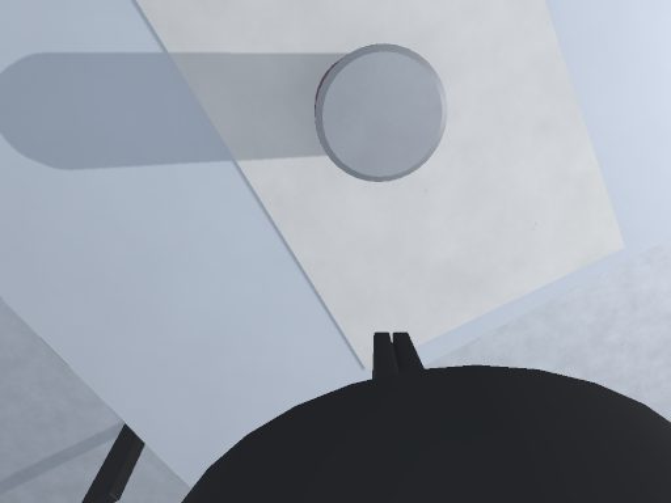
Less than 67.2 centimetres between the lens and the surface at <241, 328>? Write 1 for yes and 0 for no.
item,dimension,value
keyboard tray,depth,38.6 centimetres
1

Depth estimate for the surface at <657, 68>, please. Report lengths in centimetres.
35.6 centimetres.

